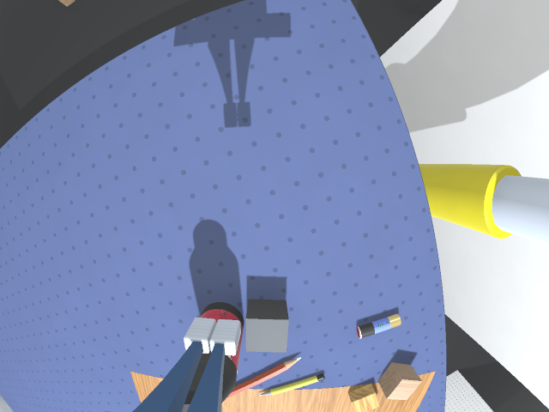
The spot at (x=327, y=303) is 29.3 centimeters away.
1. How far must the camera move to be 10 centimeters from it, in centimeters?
19.3 centimeters
